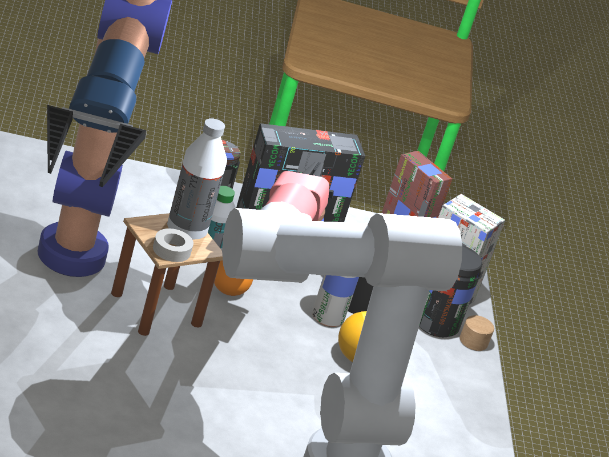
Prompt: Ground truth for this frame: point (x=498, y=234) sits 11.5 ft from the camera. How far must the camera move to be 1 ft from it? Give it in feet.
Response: 10.5 ft

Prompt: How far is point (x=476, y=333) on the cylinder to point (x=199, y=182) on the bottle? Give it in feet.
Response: 2.2 ft

